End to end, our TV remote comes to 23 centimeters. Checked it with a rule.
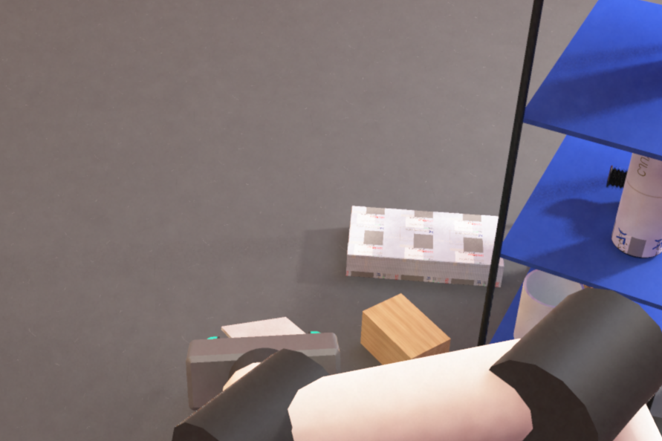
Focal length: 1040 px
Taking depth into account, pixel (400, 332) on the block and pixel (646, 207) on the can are 29 centimeters apart.
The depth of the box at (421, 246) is 127 centimeters.
